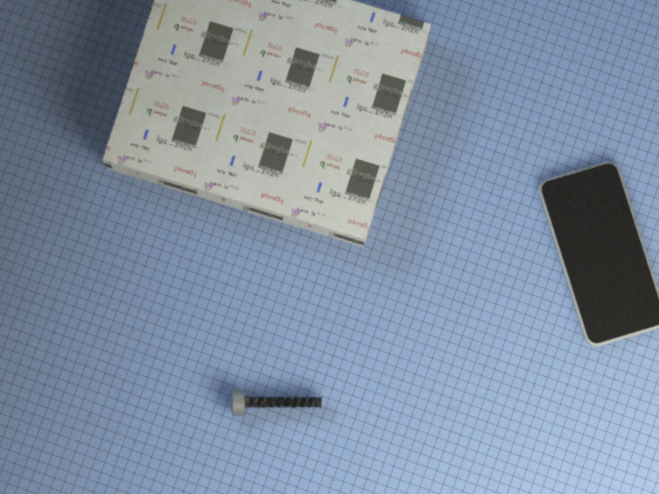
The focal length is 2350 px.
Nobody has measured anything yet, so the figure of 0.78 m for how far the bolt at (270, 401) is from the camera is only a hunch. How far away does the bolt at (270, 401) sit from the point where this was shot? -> Looks like 1.94 m.
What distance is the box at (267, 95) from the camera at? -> About 1.94 m from the camera.
